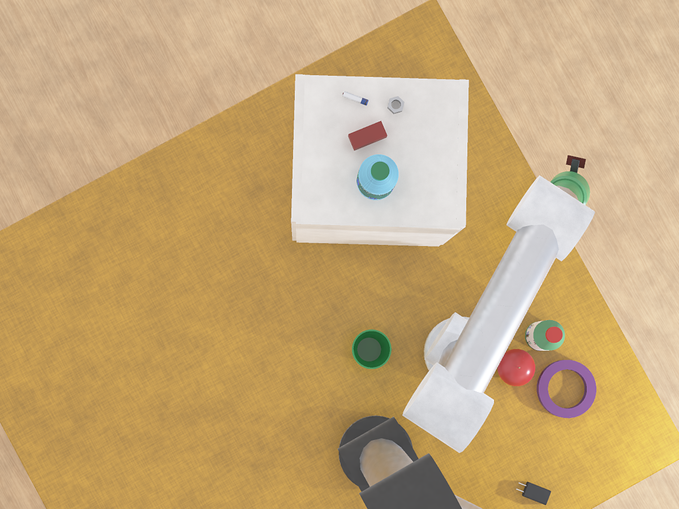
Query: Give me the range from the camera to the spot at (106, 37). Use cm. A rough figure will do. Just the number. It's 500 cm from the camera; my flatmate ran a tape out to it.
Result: 500
